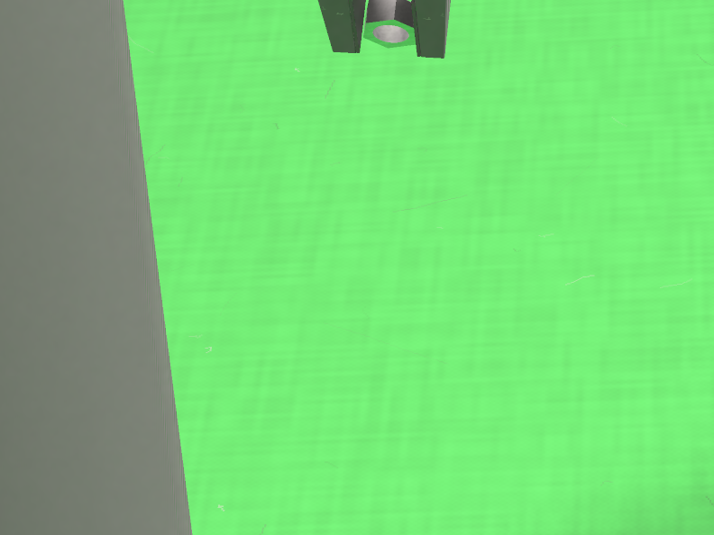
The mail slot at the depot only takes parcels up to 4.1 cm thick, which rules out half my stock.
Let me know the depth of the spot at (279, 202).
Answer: 135.2 cm.
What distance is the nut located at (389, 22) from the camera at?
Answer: 91.1 cm.
